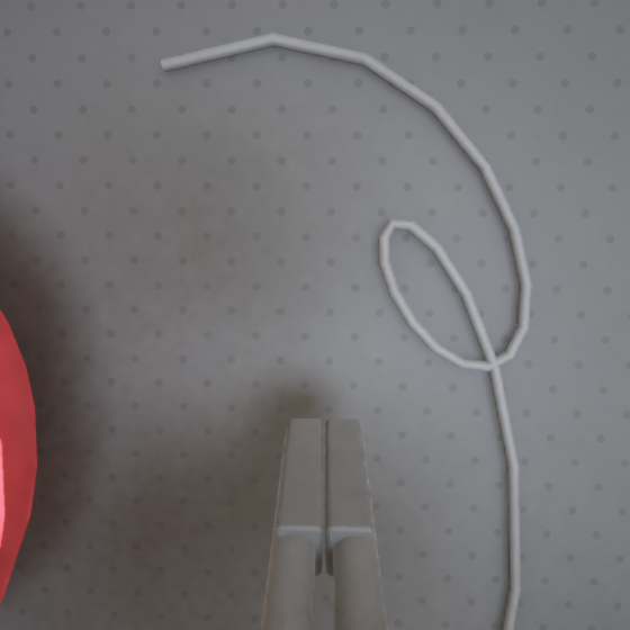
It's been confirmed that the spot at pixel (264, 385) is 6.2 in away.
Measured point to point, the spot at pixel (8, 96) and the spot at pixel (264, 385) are 5.9 in apart.
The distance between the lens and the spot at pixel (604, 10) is 5.8 in.
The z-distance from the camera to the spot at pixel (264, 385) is 6.2 in.
